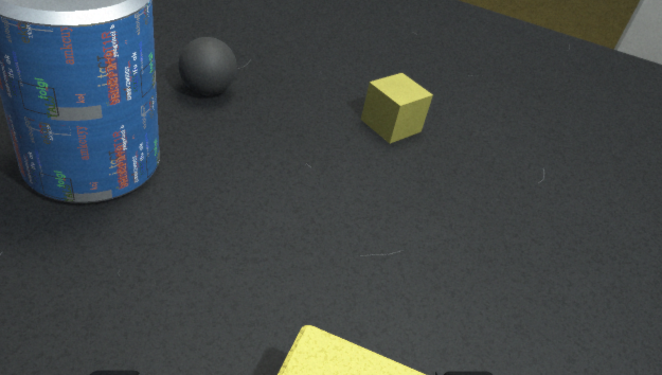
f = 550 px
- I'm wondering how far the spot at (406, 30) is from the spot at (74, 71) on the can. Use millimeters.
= 352
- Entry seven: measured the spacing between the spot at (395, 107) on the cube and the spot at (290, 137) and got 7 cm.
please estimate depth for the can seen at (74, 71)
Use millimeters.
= 233
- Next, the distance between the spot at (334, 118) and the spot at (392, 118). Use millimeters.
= 44
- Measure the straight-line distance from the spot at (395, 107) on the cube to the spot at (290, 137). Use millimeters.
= 70
